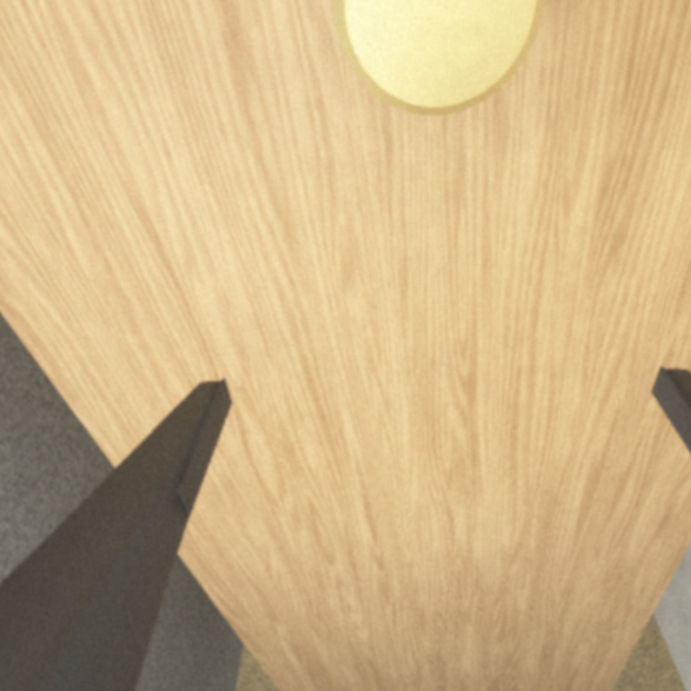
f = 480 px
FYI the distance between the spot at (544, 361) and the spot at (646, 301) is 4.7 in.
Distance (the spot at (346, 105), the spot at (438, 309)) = 8.4 in
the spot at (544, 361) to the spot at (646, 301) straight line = 4.7 in
